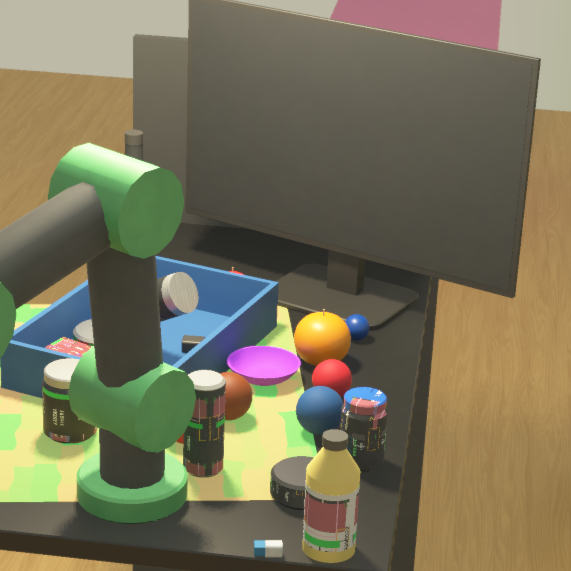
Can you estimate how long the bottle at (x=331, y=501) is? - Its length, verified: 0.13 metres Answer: 0.13 metres.
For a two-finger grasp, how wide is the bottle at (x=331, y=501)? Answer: 0.05 metres.
